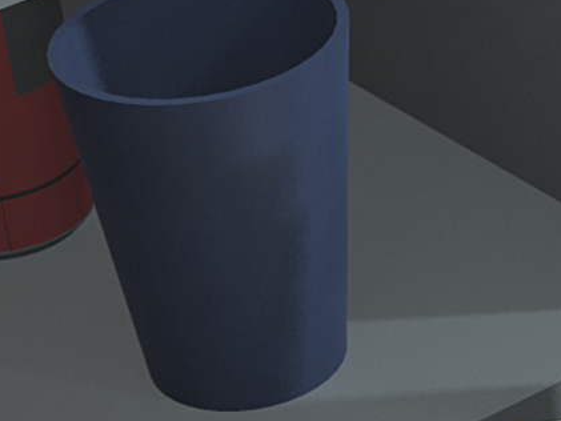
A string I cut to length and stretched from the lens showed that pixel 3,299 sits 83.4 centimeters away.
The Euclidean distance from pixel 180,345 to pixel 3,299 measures 9.6 centimeters.
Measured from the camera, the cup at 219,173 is 71.8 centimeters away.
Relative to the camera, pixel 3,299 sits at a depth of 83.4 centimeters.
